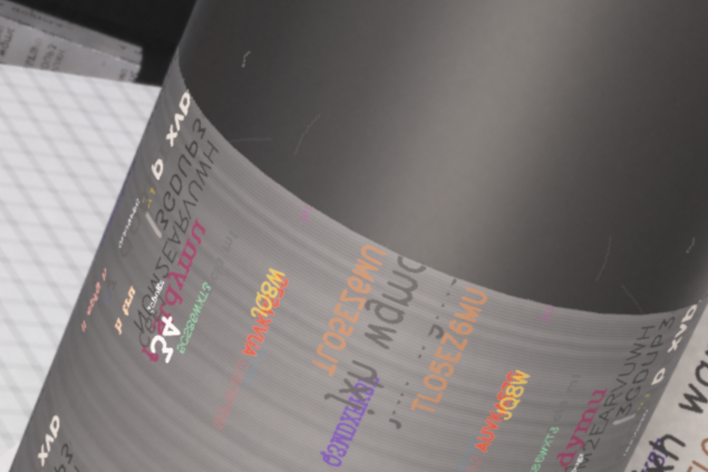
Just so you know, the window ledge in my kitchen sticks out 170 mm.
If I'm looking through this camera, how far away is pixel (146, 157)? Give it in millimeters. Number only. 429
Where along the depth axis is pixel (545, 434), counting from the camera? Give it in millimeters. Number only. 414
